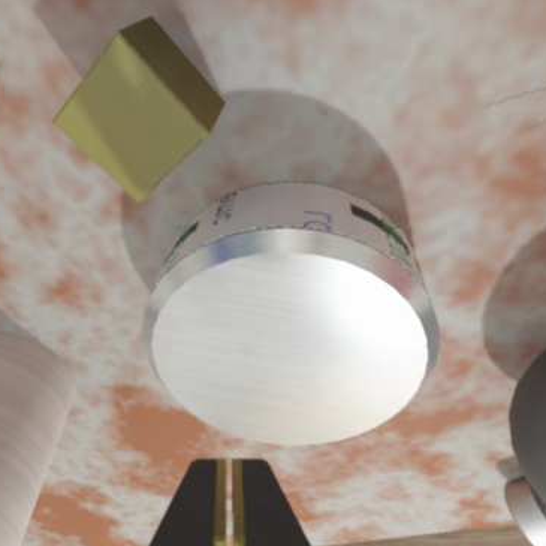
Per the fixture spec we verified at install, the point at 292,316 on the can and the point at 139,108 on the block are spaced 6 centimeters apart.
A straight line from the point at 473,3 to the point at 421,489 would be 21 centimeters long.
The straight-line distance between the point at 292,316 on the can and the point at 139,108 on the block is 6 centimeters.
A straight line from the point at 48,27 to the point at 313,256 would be 9 centimeters long.
